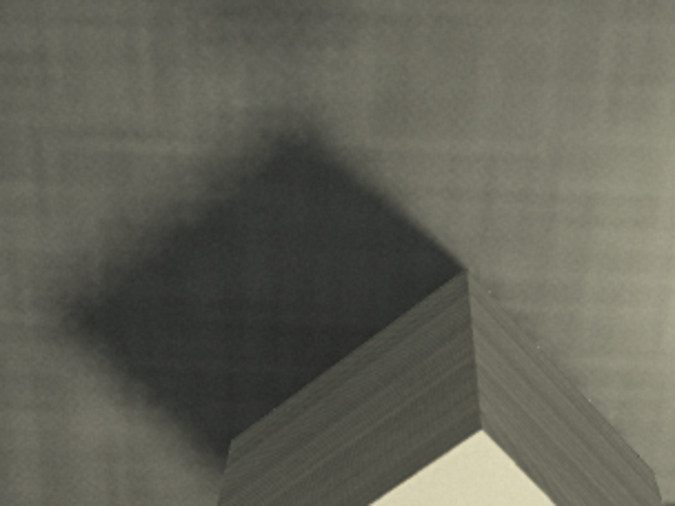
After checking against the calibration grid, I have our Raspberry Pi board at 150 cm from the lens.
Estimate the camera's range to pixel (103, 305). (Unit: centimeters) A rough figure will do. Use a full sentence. The distance from the camera to pixel (103, 305) is 24 cm.
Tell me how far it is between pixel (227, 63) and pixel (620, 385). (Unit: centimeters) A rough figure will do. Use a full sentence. In the real scene, pixel (227, 63) and pixel (620, 385) are separated by 10 cm, point to point.
